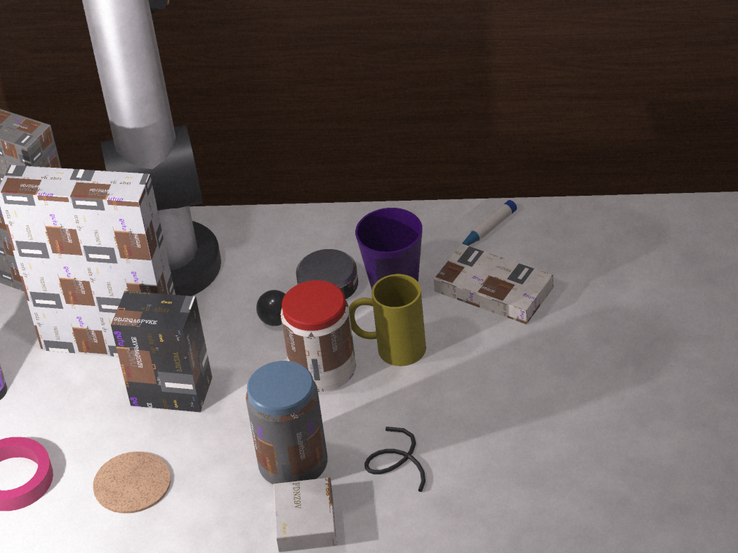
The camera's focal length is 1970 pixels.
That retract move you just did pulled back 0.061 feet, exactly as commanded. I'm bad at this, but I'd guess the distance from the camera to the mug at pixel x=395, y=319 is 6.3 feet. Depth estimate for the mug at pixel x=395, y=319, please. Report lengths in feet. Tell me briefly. Around 8.5 feet.
